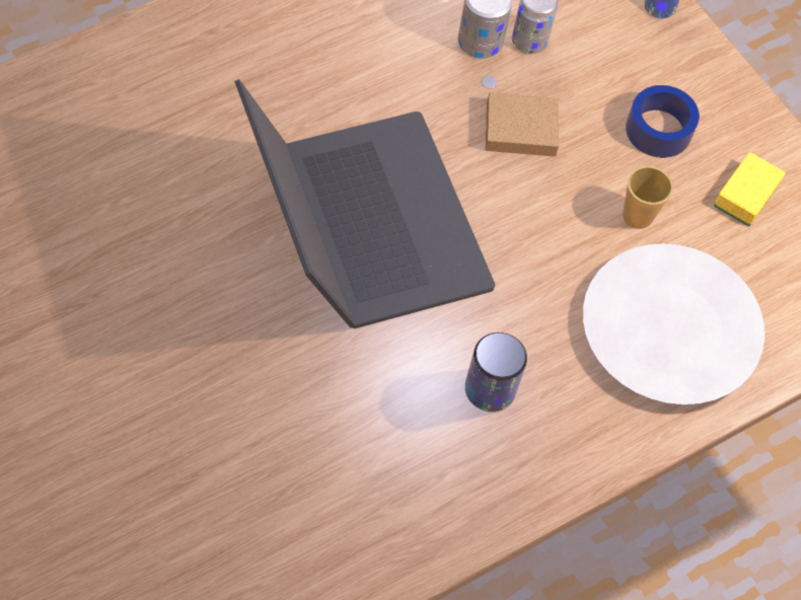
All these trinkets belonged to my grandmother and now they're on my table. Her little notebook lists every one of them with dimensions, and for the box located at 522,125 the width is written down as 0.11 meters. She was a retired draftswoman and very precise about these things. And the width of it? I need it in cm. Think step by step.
Real size = 11.0 cm (given)
No estimate is needed, so the answer is 11.0 cm.
